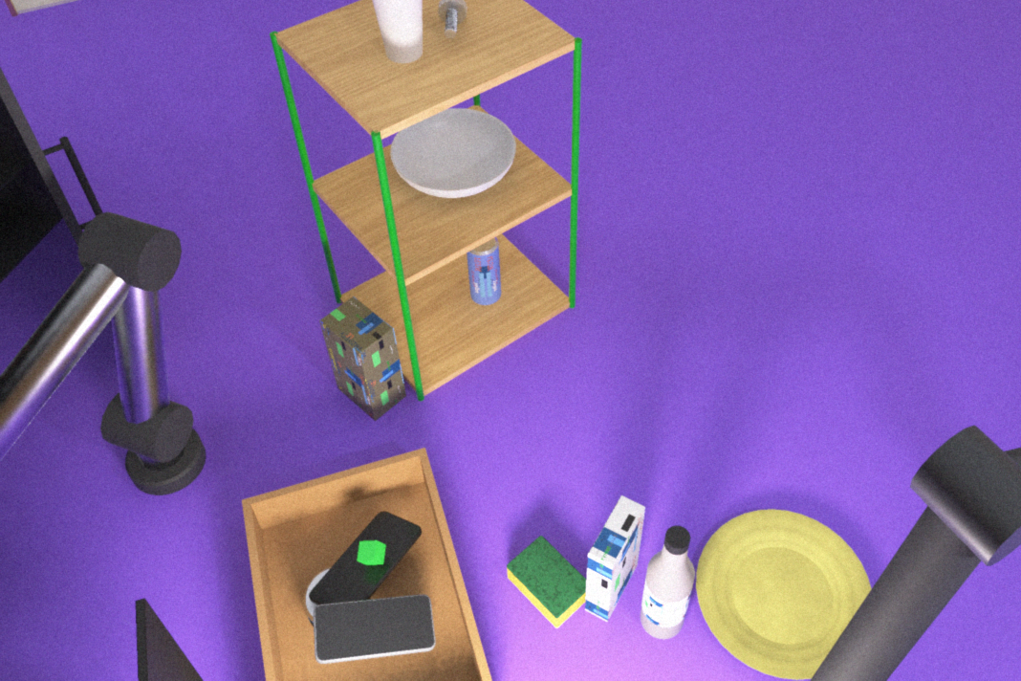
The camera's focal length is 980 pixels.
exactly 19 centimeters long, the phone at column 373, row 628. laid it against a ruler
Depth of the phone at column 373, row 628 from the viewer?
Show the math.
Actual span ~ 19.0 cm, as given
Opposite edges: (313, 635), (432, 621)
Span in pixels = sqrt((432 - 313)**2 + (635 - 621)**2) = 120 px
Depth = focal length * actual span / span in pixels = 980 * 19.0 / 120 = 155.2 cm
